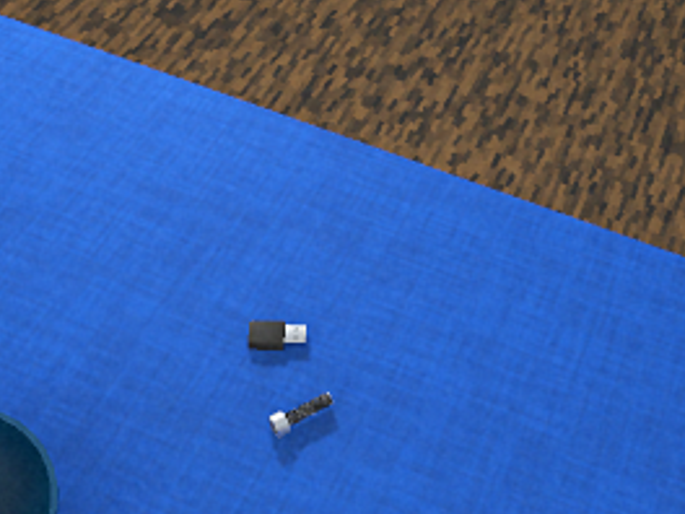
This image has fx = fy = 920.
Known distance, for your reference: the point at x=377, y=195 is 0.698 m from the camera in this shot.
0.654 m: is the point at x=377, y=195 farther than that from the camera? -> yes
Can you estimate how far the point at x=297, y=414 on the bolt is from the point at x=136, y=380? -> Straight line: 0.109 m.
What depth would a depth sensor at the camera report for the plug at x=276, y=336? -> The depth is 0.611 m.
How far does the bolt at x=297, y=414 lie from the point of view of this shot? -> Depth: 0.574 m.
